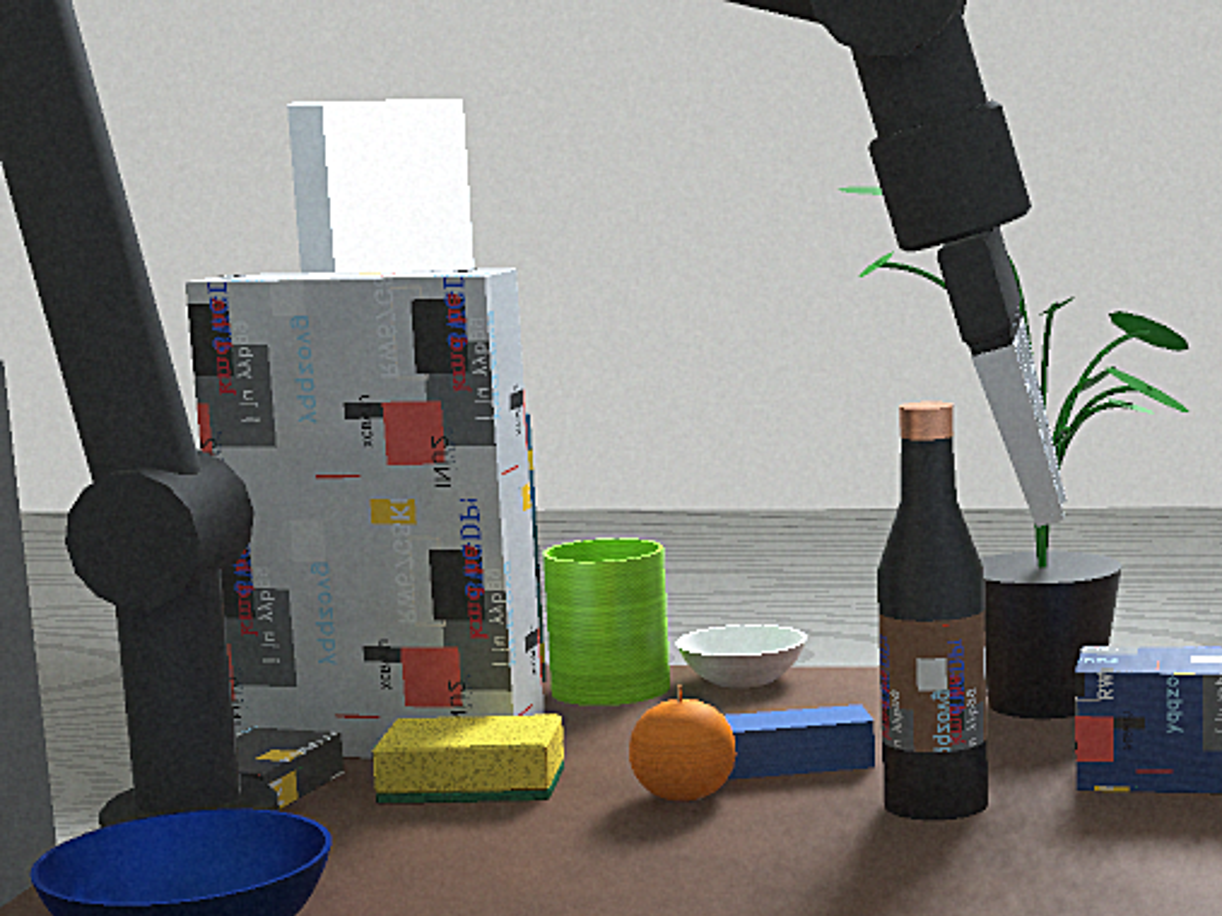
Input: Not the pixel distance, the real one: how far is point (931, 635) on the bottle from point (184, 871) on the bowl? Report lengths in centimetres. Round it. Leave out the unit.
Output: 42
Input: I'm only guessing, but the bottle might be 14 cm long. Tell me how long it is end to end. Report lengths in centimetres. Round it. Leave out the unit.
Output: 23
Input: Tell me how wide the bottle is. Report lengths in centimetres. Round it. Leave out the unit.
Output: 6
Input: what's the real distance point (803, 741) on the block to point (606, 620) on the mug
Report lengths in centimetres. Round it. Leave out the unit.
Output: 22
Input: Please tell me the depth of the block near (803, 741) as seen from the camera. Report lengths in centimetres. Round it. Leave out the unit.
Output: 136
